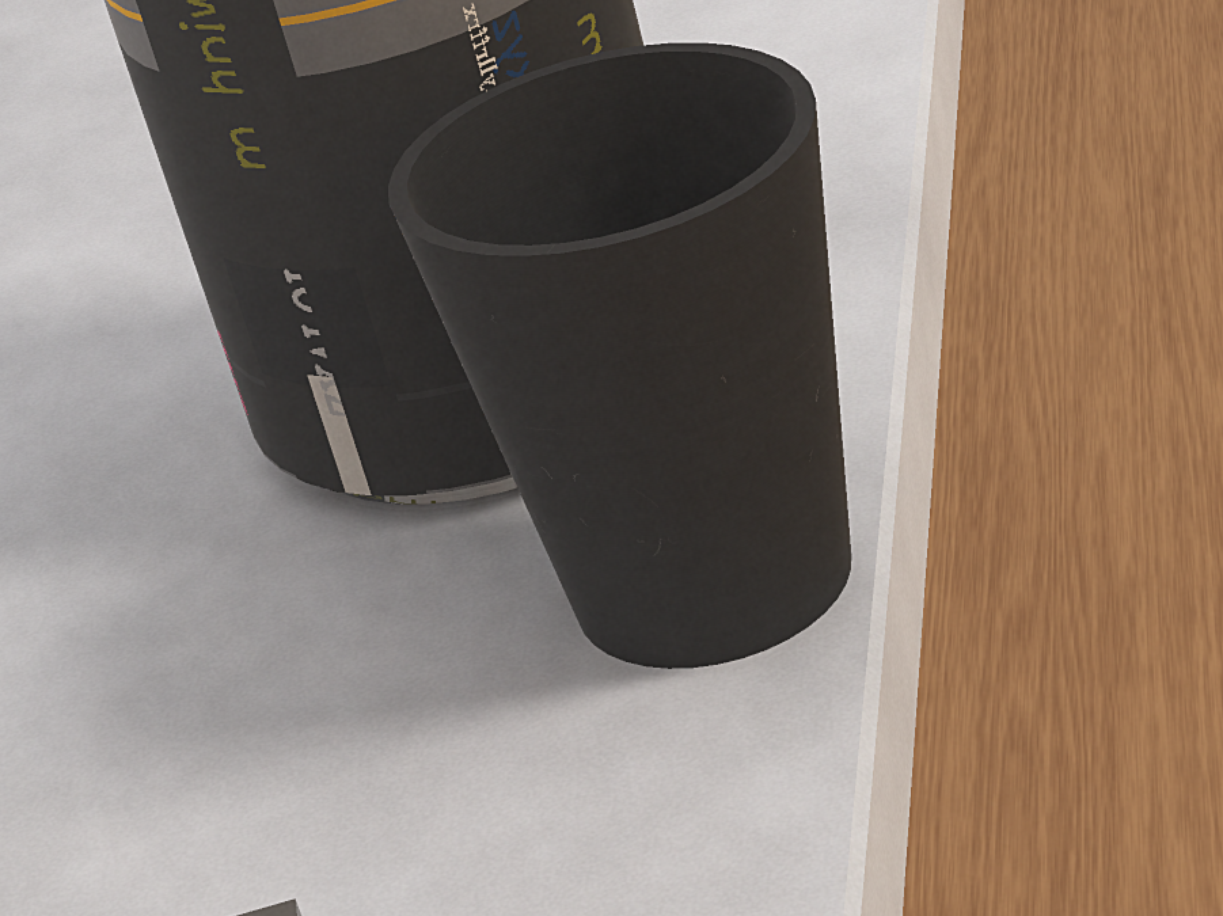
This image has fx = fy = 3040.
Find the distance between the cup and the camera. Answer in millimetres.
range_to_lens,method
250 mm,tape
250 mm
